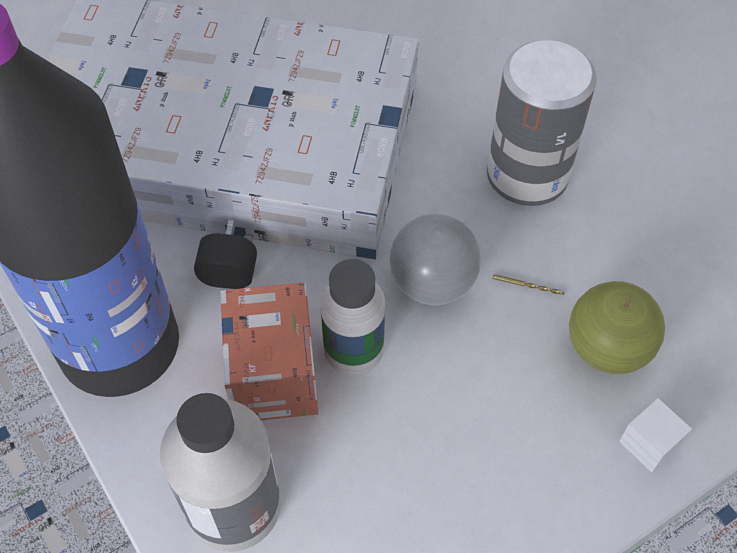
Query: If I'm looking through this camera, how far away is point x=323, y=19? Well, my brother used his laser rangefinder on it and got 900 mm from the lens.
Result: 900 mm
